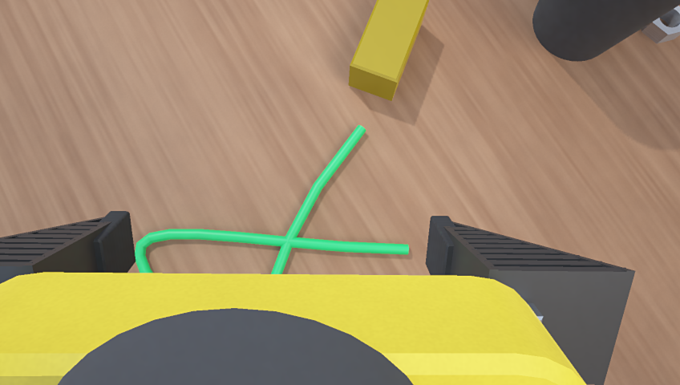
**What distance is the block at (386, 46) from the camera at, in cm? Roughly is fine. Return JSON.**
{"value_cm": 25}

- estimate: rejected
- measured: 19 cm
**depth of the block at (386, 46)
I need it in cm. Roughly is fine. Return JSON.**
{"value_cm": 19}

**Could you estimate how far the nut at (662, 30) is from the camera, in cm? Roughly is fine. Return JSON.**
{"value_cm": 21}

